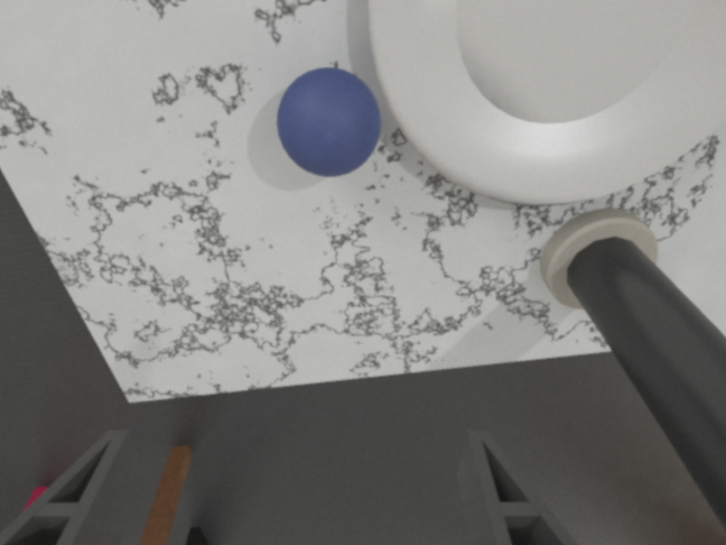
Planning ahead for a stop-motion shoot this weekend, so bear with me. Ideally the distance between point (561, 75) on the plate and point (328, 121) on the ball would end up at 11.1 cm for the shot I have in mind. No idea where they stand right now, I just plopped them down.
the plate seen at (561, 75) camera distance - 33.5 cm.
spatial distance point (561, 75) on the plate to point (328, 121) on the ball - 16.9 cm.
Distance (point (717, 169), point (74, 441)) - 194.6 cm.
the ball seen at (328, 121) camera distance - 28.4 cm.
